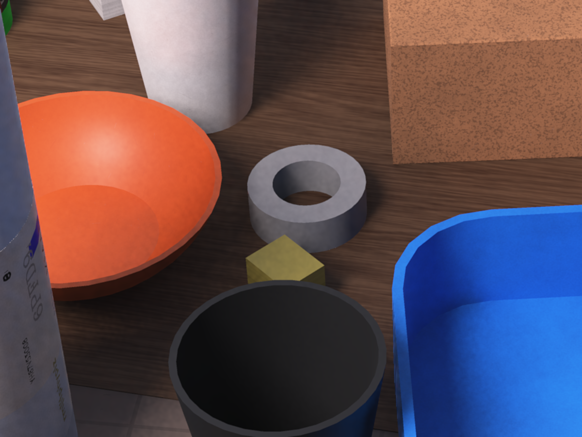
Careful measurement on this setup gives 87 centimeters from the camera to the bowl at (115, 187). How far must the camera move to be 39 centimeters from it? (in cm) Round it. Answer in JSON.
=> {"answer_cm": 48}
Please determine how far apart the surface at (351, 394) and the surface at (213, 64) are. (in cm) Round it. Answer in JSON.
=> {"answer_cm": 20}
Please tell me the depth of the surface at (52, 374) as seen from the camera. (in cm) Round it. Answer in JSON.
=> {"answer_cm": 70}
